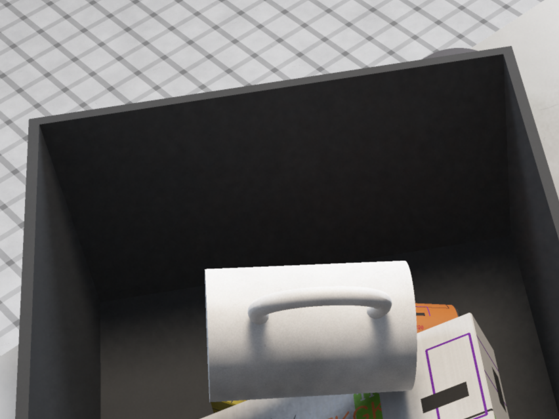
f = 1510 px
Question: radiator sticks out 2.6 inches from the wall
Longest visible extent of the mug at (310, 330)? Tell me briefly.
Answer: close to 4.4 inches

